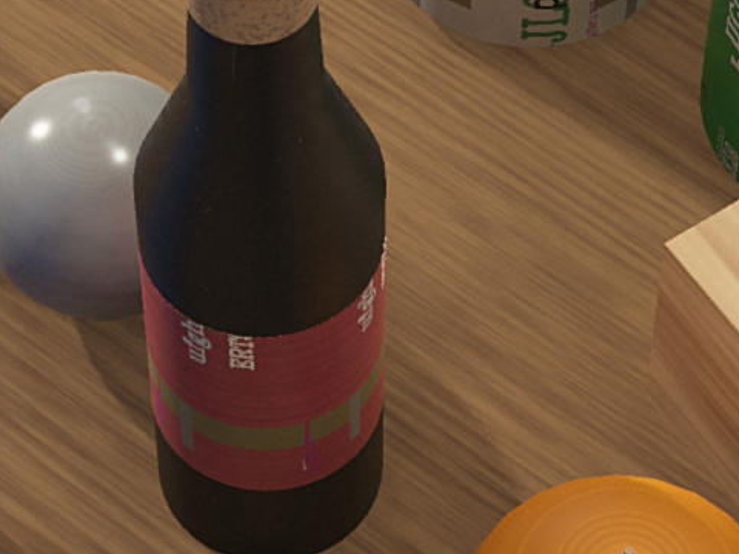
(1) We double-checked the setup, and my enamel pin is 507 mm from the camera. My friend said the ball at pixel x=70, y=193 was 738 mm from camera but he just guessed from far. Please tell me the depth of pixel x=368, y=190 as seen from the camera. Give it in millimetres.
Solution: 923 mm
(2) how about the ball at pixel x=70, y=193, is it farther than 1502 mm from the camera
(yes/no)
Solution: no
